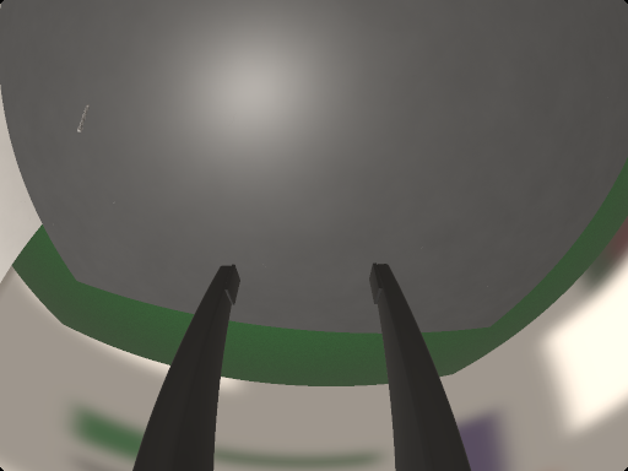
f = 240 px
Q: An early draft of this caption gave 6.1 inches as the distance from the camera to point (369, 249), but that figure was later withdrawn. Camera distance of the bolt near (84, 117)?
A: 5.3 inches
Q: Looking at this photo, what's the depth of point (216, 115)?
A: 6.3 inches
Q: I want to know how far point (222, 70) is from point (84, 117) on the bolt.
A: 6 inches
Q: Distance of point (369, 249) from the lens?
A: 10.3 inches
